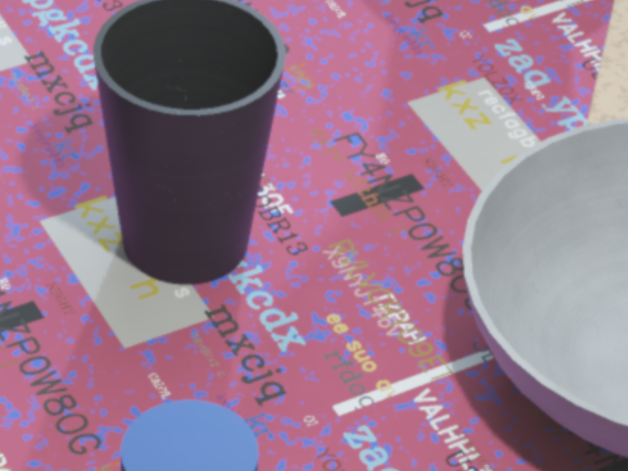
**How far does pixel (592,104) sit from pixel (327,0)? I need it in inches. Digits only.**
5.8

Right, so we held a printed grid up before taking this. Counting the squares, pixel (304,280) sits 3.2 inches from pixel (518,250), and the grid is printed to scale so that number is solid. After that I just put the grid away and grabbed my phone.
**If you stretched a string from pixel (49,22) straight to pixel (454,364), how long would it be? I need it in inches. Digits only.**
9.7

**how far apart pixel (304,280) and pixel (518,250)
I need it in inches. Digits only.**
3.2

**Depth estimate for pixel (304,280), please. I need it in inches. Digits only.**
37.6

